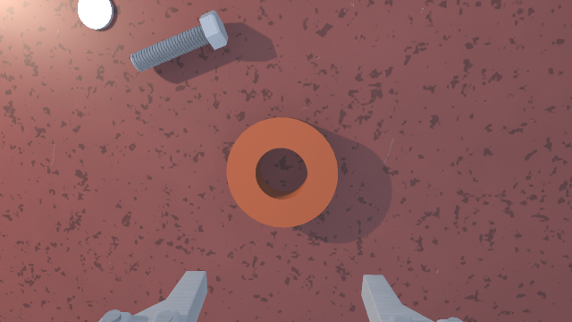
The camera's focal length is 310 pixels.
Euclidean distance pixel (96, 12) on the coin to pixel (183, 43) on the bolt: 6.9 cm
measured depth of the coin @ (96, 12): 20 cm
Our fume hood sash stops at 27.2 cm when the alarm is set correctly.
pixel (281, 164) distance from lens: 20.5 cm
